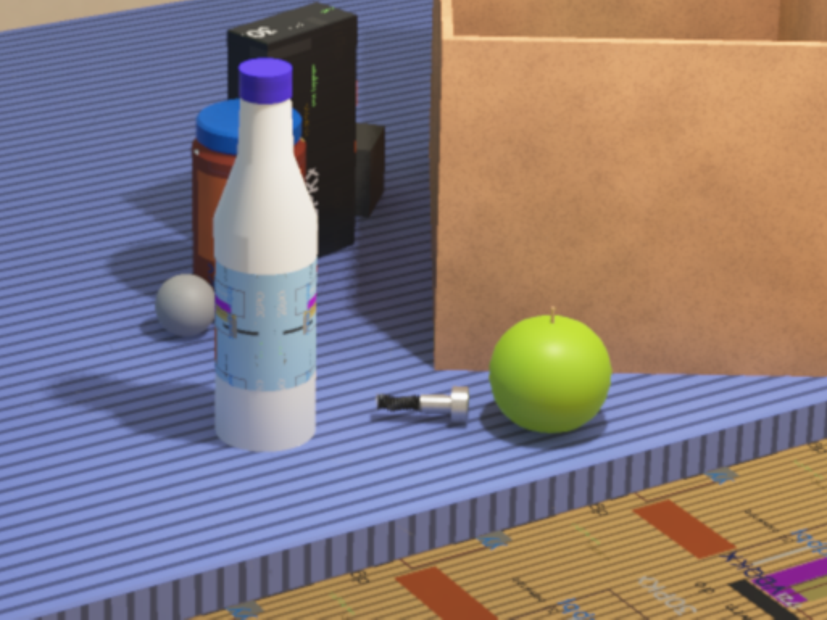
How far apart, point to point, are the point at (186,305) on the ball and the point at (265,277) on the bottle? 0.18 metres
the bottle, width 0.06 metres
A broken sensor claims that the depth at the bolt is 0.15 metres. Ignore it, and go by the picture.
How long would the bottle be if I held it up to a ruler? 0.24 metres
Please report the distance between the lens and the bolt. 1.74 metres
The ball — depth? 1.83 metres
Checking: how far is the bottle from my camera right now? 1.66 metres
